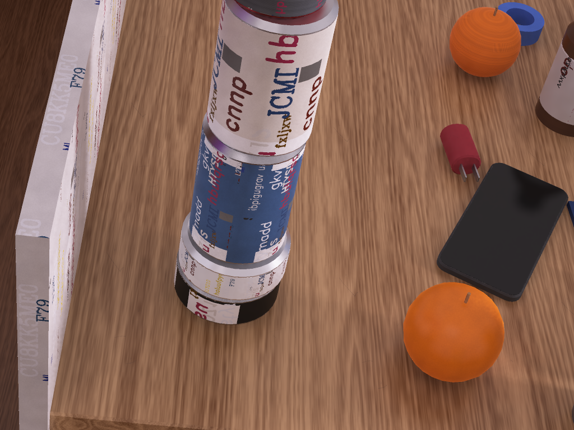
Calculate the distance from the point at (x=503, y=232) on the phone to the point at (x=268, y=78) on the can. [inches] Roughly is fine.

about 15 inches

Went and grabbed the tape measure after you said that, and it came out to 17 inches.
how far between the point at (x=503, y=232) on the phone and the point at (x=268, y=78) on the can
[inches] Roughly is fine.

17 inches

